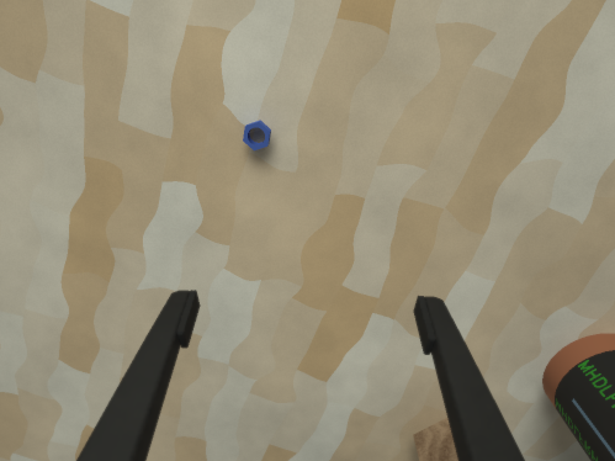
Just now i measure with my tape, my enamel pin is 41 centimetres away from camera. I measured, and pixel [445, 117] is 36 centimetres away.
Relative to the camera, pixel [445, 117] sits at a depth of 36 centimetres.
